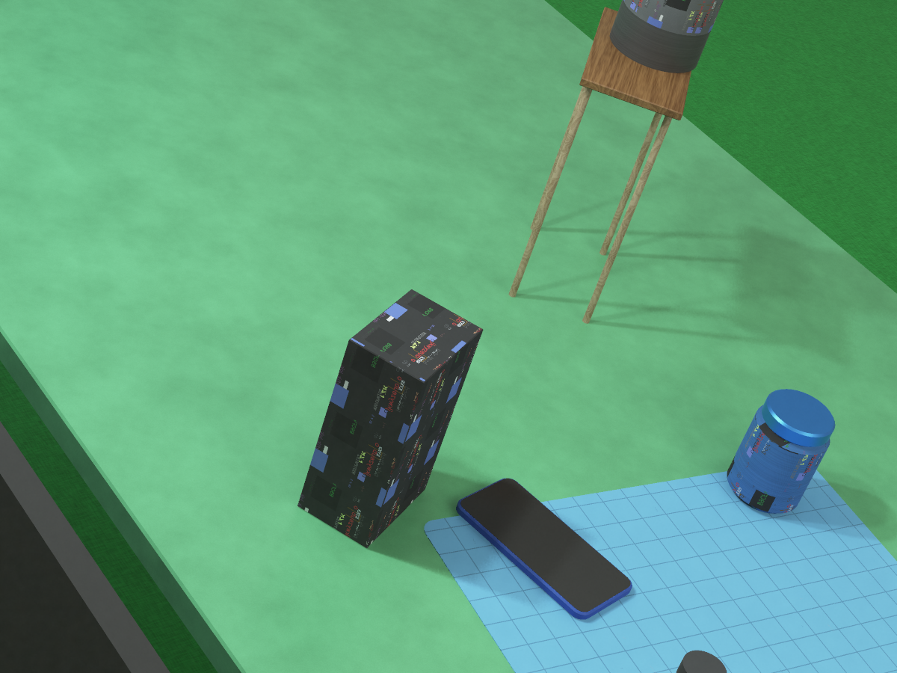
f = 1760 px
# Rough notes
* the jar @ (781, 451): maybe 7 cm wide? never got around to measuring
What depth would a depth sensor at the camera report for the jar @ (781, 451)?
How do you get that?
True size: about 6.8 cm
Opposite edges: (745, 433), (816, 469)
Size in pixels = sqrt((816 - 745)^2 + (469 - 433)^2) = 80 px
Distance from the camera = focal length * true size / size in pixels = 1760 * 6.8 / 80 = 149.6 cm
